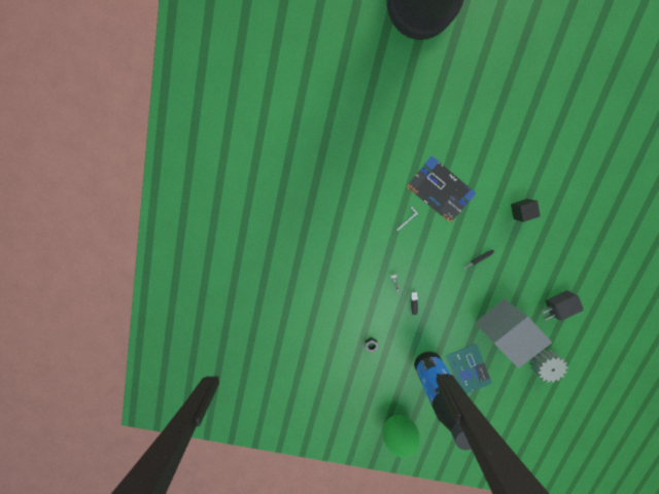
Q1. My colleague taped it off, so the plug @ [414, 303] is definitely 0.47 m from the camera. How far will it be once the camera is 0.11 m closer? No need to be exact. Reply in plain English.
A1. That would be 0.36 m.

